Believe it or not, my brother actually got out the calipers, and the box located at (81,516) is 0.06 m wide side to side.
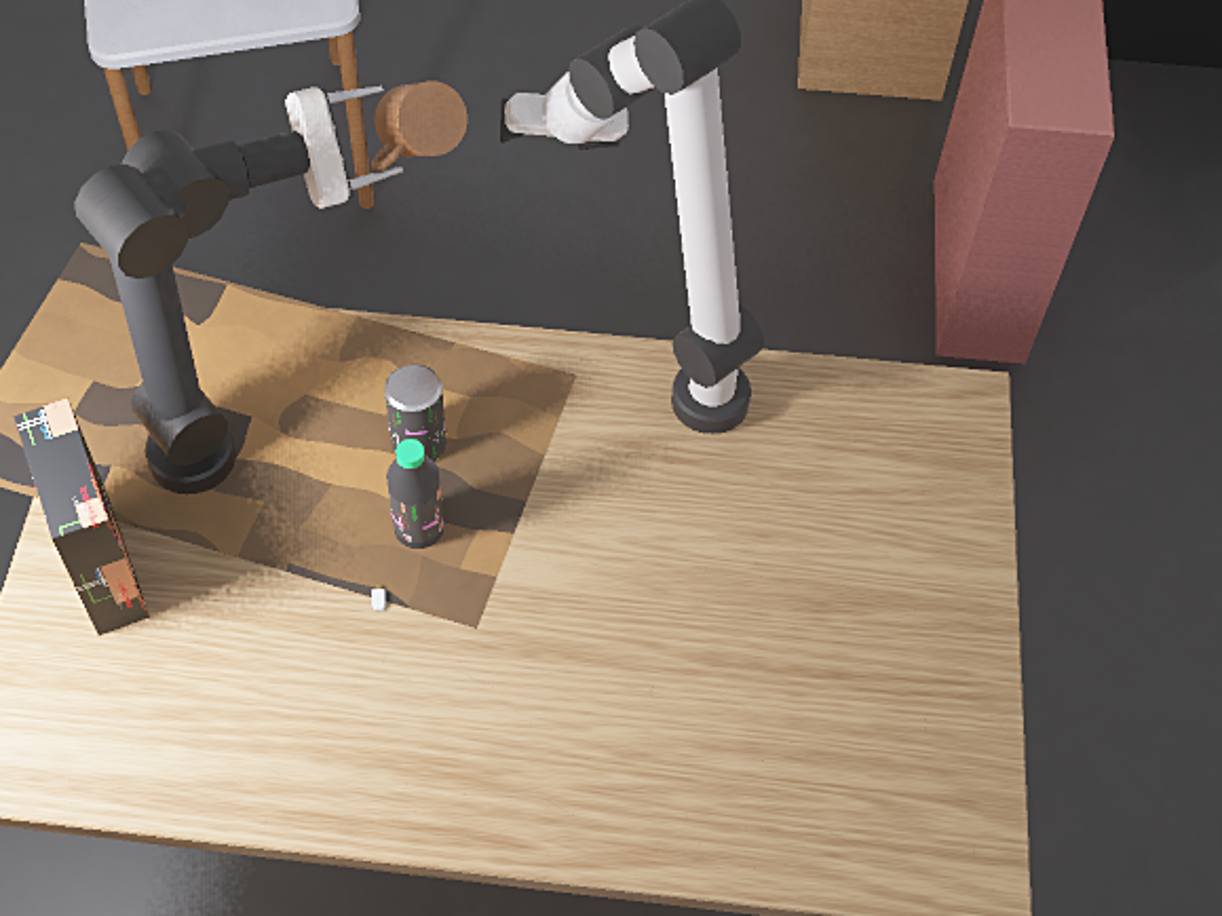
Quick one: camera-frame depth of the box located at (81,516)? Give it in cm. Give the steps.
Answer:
Actual size ≈ 6.0 cm (from the question)
Edge pixels: (48, 528), (110, 507)
Size in pixels = √((110 − 48)² + (528 − 507)²) = 65 px
Focal length ≈ 1700 px
Depth = focal length × actual size ÷ size in pixels = 1700 × 6.0 ÷ 65 = 156.9 cm
